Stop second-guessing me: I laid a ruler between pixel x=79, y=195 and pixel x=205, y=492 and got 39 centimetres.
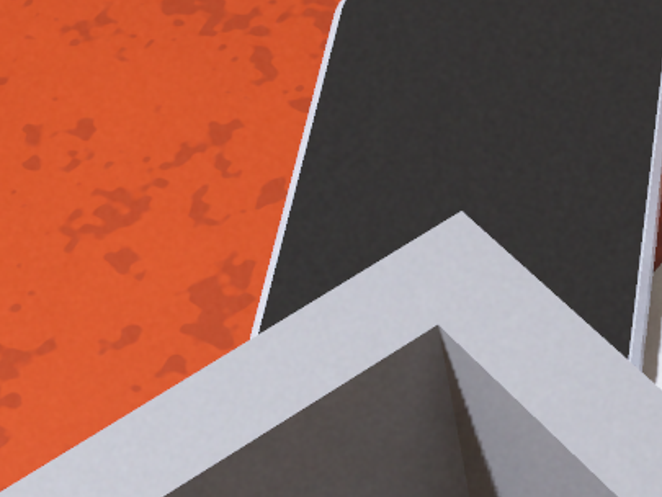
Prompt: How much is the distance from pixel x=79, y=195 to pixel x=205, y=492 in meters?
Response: Straight line: 0.39 meters.

